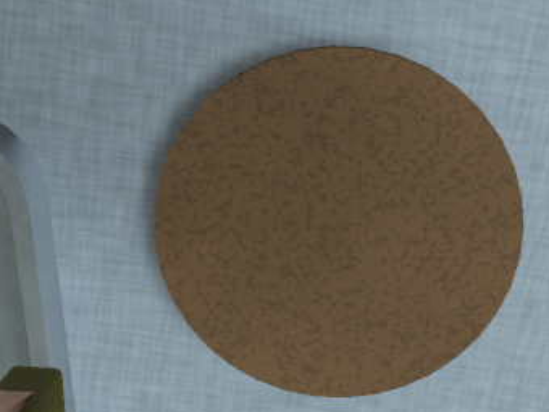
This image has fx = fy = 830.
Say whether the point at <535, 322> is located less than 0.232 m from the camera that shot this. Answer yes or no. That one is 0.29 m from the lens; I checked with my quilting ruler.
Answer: no
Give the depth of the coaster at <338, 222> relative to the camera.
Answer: around 0.278 m
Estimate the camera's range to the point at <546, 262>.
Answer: around 0.283 m
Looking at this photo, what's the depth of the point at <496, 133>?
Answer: around 0.265 m
